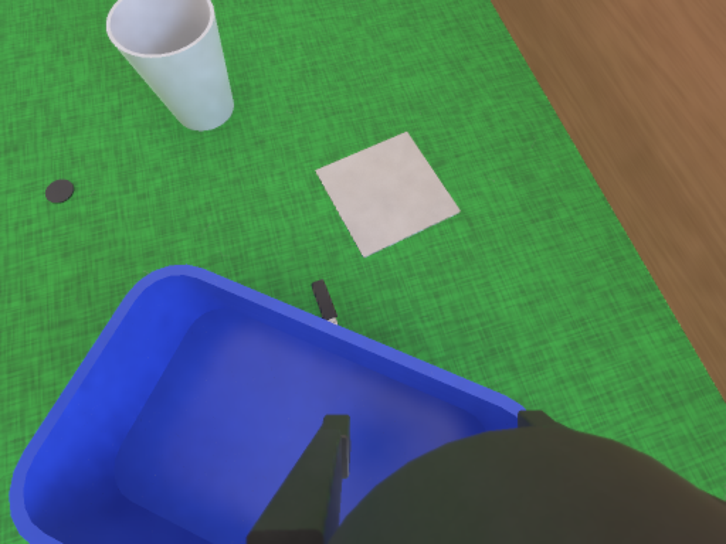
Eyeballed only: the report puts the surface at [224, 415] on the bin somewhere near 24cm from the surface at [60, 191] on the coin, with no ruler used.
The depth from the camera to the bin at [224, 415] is 31cm.
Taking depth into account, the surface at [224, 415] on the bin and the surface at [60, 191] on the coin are 26cm apart.
